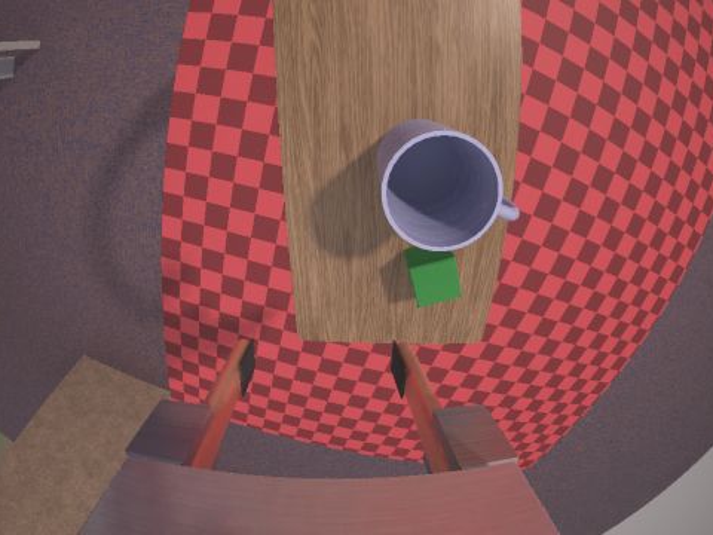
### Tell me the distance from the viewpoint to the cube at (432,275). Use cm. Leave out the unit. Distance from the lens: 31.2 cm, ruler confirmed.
31.2

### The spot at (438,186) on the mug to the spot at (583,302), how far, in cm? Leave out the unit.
24.9

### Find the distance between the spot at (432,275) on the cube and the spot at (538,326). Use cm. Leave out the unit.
19

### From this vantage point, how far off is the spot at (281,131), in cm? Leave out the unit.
29.7

